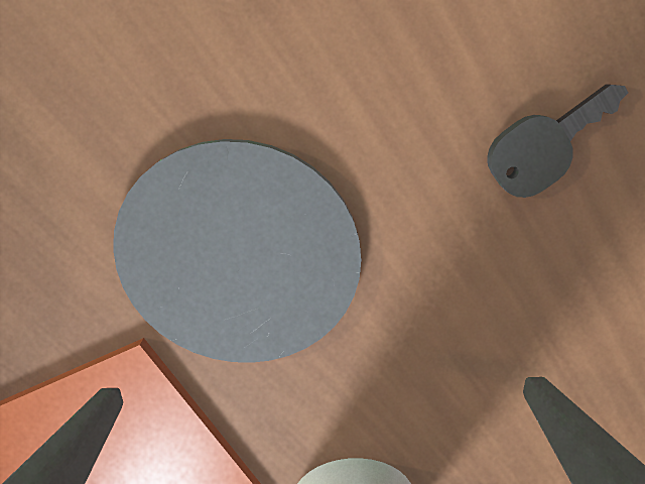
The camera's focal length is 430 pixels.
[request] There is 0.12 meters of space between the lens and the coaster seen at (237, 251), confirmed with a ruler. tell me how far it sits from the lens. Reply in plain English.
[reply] From what you told me, 0.12 meters.
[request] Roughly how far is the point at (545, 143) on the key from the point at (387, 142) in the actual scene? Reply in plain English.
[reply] It comes to 0.04 meters.
